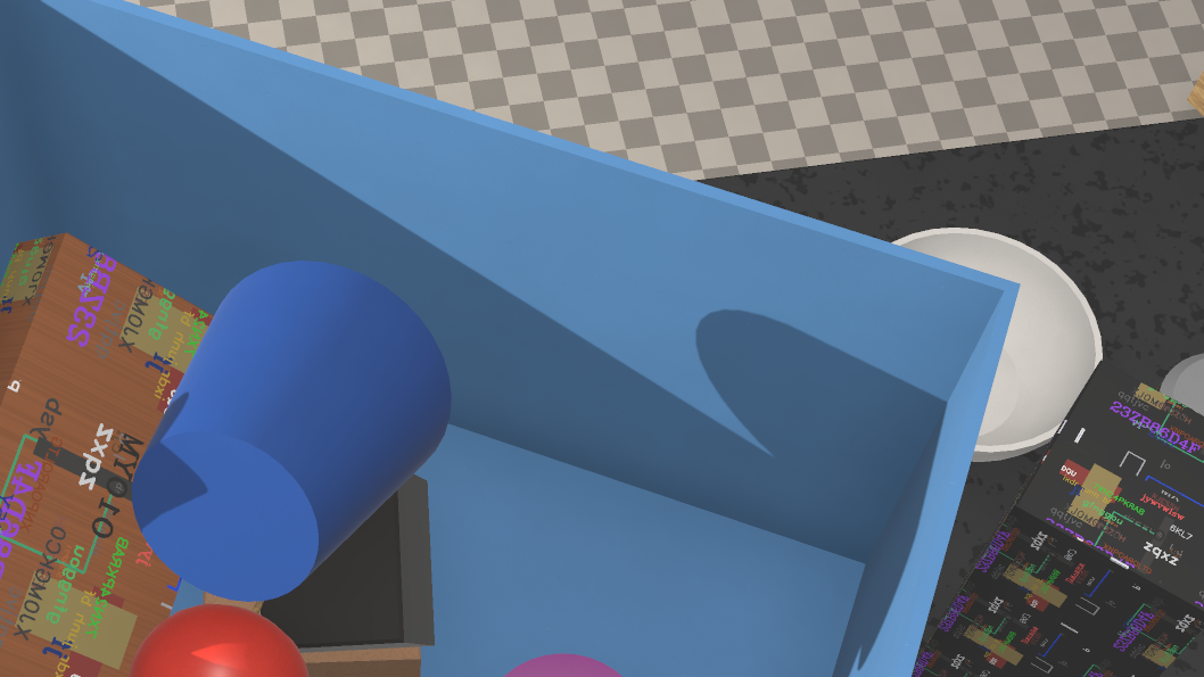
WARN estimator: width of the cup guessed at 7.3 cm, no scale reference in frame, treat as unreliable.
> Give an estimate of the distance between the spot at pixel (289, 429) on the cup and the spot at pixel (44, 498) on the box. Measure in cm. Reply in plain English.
I'd say 16.6 cm.
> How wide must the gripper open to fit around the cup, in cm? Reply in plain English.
Maybe 7.8 cm.
